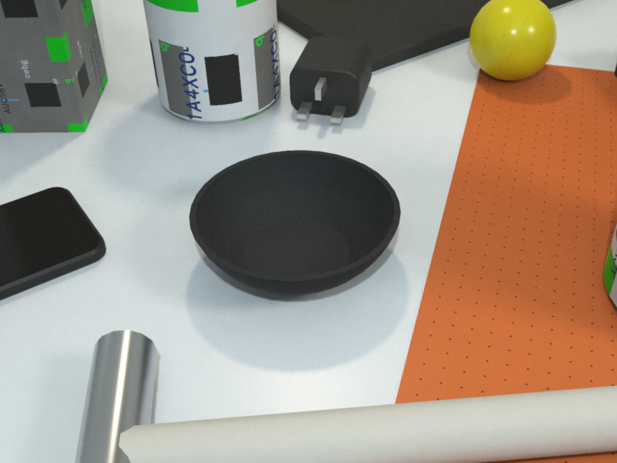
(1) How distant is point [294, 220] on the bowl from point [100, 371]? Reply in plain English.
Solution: approx 0.144 m
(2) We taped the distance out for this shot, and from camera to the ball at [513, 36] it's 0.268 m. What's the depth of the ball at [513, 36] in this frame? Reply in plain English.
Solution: The answer is 0.268 m.
